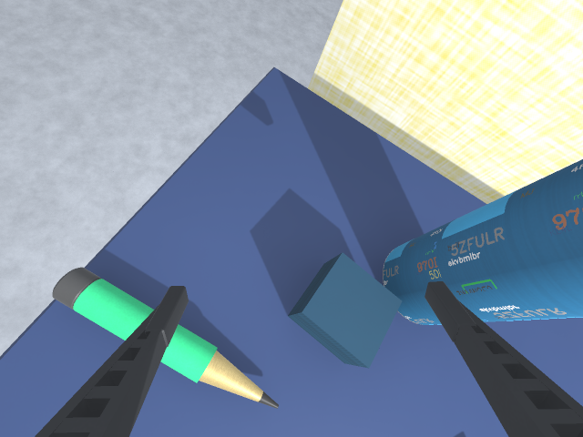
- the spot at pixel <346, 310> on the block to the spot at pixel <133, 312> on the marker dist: 4 inches
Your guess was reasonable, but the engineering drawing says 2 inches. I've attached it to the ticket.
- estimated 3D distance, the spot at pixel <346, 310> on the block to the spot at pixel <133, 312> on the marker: 2 inches
